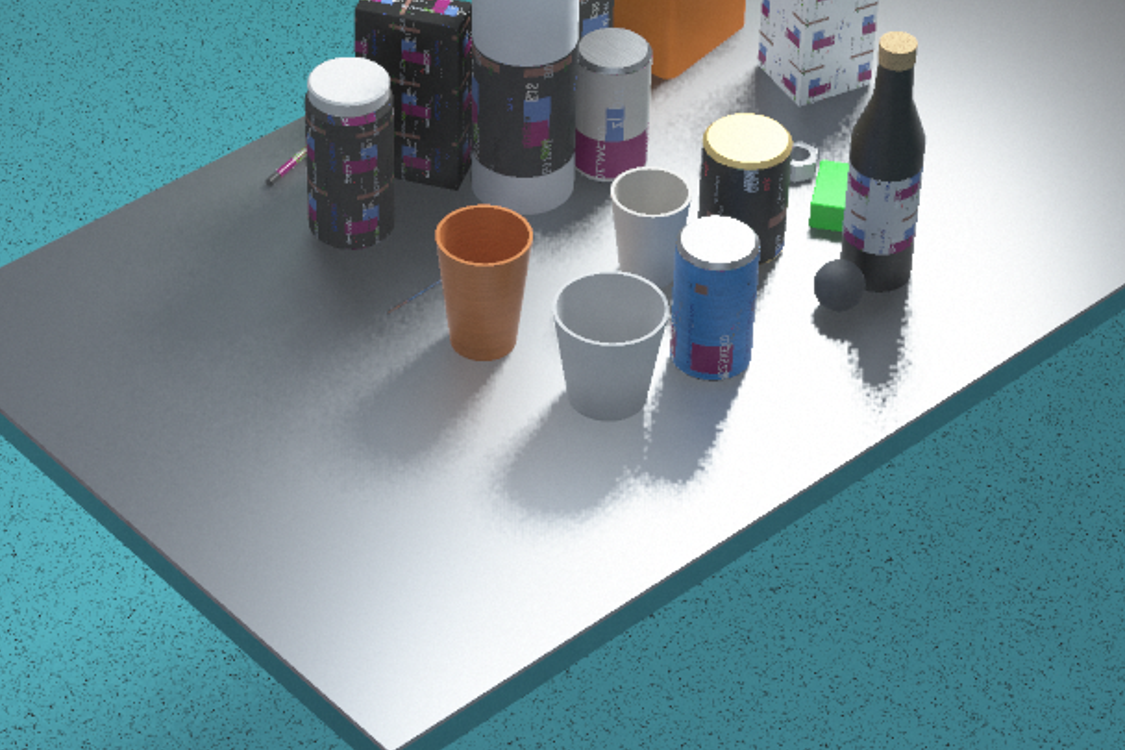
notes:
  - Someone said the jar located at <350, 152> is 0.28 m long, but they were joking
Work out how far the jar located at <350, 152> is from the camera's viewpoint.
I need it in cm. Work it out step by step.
Real size ≈ 16.2 cm
Endpoints: (348, 58), (351, 248)
Apparent size = √((351 - 348)² + (248 - 58)²) = 190 px
Focal length ≈ 3330 px
Depth = focal length × real size / apparent size = 3330 × 16.2 / 190 = 283.9 cm
